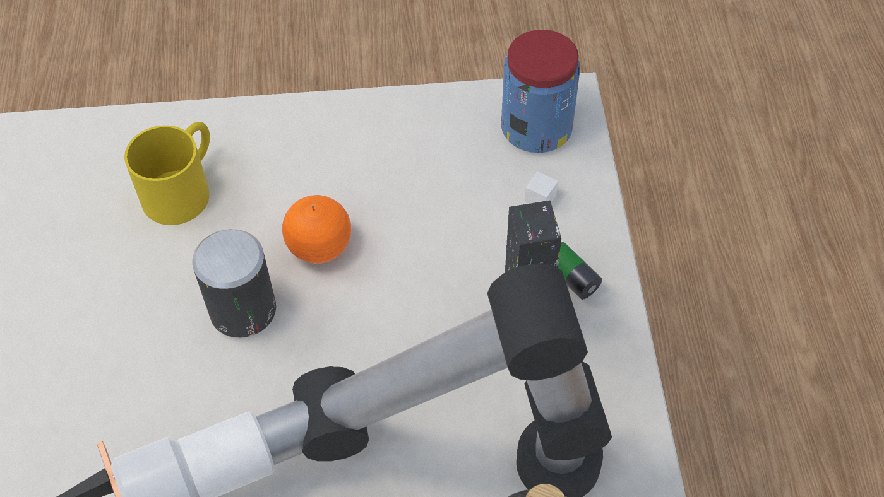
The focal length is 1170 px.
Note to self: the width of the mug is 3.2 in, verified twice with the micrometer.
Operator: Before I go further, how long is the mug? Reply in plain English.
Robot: 4.5 in end to end.
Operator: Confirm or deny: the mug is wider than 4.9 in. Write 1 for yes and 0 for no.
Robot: 0
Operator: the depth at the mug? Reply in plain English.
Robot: That's 54.8 in.
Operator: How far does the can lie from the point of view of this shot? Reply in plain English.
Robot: It's 47 in away.
